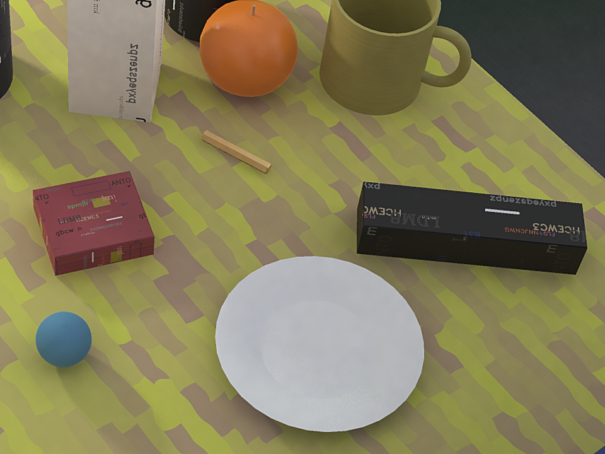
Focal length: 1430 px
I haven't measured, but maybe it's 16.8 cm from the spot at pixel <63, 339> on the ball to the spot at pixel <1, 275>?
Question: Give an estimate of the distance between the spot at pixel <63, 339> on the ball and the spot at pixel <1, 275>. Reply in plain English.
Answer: Close to 10.2 cm.

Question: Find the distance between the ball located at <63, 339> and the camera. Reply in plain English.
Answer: 100.9 cm or so.

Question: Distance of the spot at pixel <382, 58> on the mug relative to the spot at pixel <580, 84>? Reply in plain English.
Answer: ~143.2 cm

